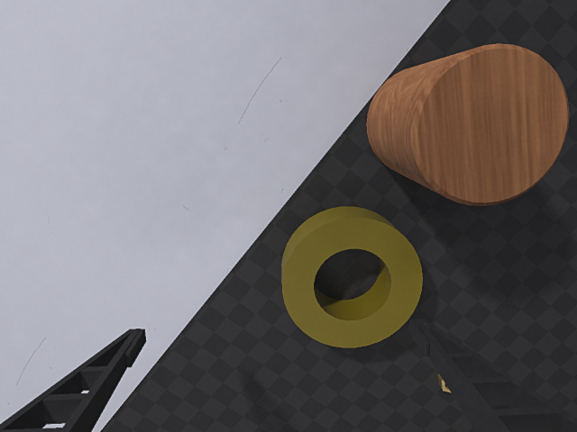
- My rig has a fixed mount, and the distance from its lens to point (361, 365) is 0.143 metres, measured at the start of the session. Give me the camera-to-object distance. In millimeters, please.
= 143
